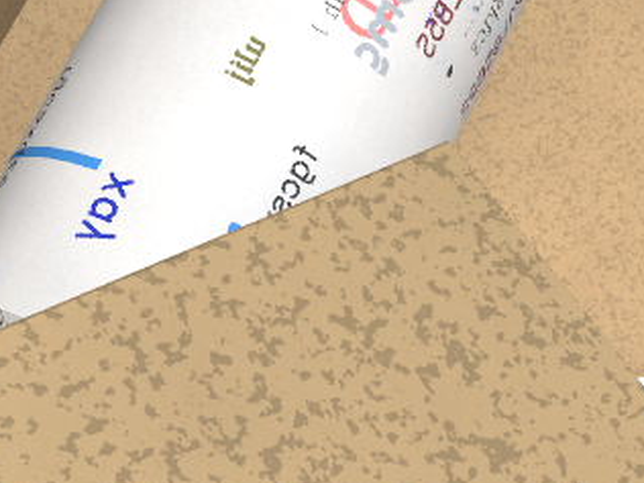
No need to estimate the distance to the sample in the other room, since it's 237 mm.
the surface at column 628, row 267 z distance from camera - 370 mm
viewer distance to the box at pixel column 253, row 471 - 243 mm
